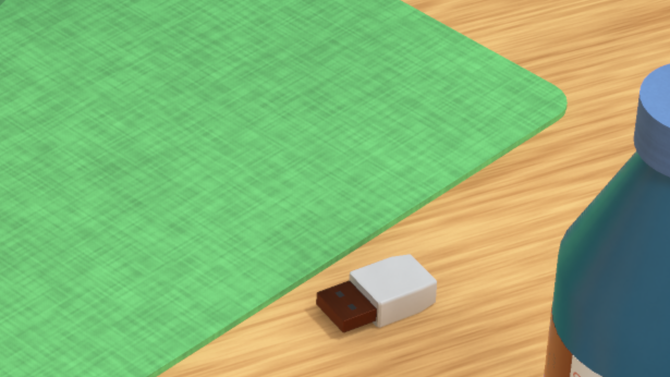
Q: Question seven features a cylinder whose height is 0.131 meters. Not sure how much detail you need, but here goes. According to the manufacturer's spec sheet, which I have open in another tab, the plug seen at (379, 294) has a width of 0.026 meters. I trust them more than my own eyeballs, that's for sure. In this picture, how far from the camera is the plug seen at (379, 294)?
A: 1.11 meters
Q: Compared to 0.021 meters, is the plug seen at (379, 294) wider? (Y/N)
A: Y
